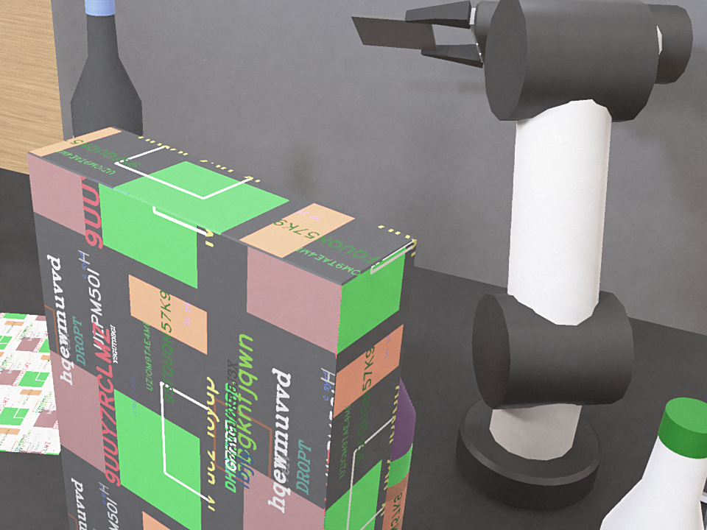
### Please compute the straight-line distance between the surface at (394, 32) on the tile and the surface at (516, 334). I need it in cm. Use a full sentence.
Between the surface at (394, 32) on the tile and the surface at (516, 334), the distance is 58.4 cm.

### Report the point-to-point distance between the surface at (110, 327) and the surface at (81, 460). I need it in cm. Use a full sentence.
A string stretched from the surface at (110, 327) to the surface at (81, 460) would measure 12.1 cm.

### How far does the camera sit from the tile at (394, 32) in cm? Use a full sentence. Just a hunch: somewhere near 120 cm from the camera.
The distance from the camera to the tile at (394, 32) is 112 cm.

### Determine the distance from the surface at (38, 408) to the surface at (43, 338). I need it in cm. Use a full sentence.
The Euclidean distance from the surface at (38, 408) to the surface at (43, 338) measures 11.5 cm.

